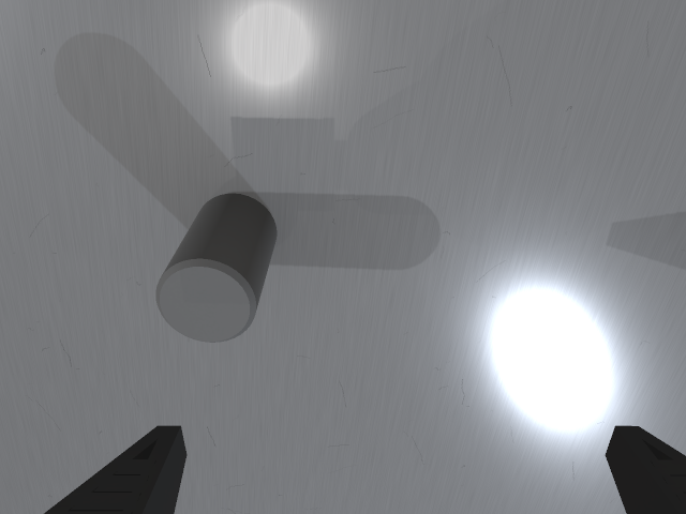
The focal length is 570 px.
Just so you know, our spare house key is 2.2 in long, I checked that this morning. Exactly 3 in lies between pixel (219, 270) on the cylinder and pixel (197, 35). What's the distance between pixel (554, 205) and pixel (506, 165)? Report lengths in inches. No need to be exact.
Straight line: 1 in.

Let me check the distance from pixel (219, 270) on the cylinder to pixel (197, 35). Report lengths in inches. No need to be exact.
It comes to 3 in.

